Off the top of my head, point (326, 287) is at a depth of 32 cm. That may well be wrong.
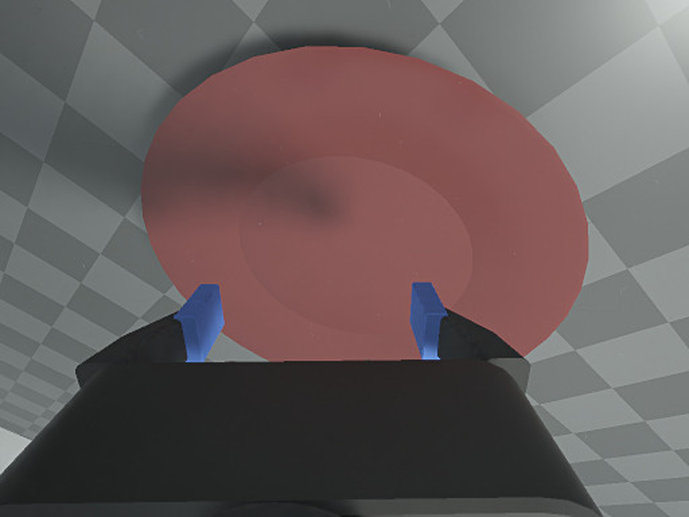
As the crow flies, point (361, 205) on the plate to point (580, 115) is 11 cm.
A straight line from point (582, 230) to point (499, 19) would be 10 cm long.
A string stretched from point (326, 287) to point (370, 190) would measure 8 cm.
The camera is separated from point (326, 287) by 26 cm.
